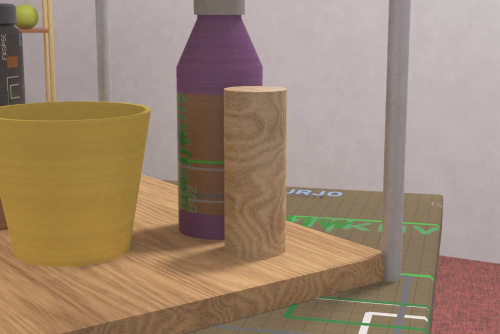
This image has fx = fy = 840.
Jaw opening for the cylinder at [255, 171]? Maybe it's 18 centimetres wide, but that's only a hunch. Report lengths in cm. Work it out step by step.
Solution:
Depth ~ 45.4 cm
Edges: (224, 172), (286, 172)
Size in the image = 286 - 224 = 62 px
True size = depth * size in the image / focal length = 45.4 * 62 / 840 = 3.4 cm
